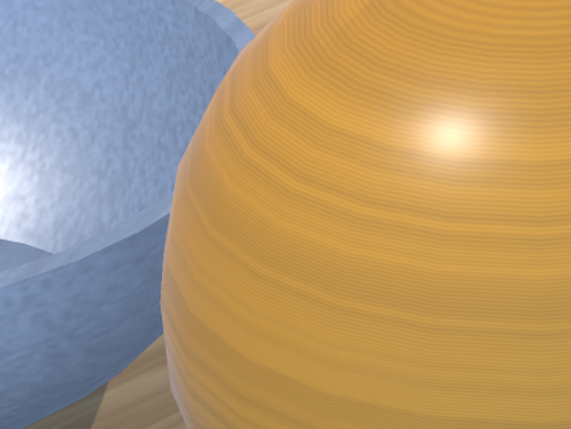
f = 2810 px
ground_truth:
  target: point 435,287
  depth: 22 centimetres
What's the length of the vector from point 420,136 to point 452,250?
1 centimetre
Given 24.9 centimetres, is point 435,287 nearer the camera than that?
yes
